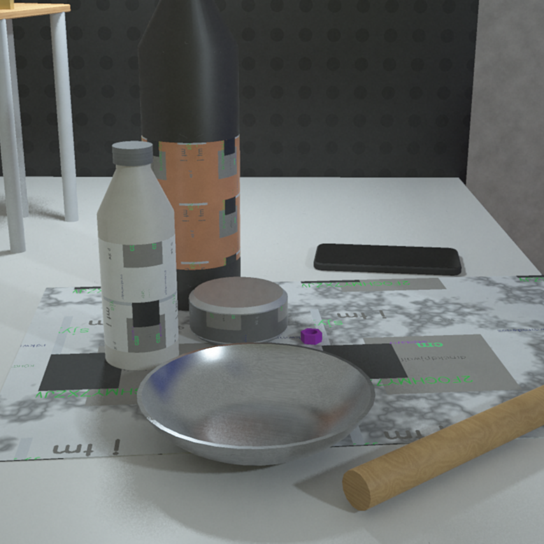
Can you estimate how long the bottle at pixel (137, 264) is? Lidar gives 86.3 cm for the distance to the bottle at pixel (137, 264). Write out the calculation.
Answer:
Depth = 86.3 cm (given)
Opposite edges: (132, 141), (141, 369)
Size in pixels = sqrt((141 - 132)^2 + (369 - 141)^2) = 228 px
Focal length ≈ 930 px
Physical size = depth * size in pixels / focal length = 86.3 * 228 / 930 = 21.2 cm
